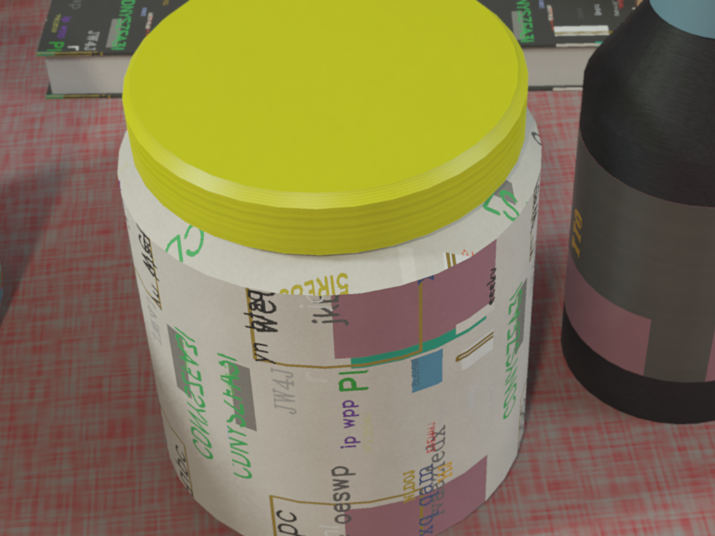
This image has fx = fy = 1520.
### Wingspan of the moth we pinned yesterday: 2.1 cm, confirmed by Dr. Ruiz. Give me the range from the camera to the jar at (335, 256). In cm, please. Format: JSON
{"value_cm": 27.7}

